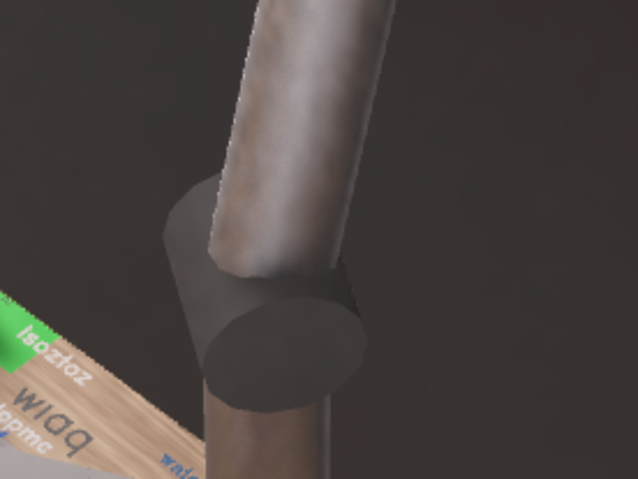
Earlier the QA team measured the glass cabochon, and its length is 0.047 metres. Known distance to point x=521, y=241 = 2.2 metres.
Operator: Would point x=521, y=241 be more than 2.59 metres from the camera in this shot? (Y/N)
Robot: N
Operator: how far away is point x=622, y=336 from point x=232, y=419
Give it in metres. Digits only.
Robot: 0.2
